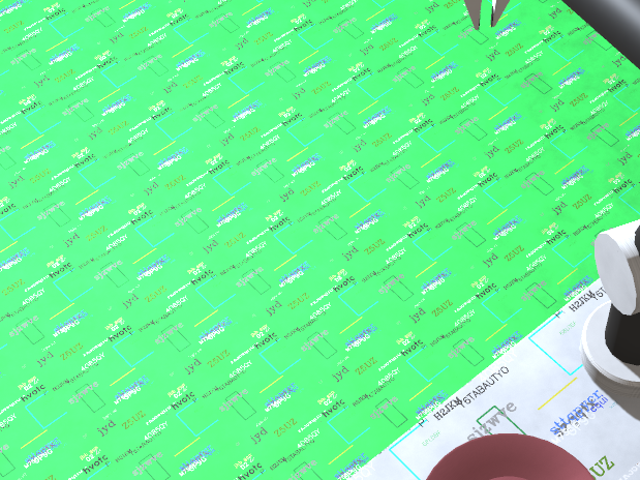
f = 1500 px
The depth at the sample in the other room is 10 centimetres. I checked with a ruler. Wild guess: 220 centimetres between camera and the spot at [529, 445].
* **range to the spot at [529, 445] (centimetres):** 172
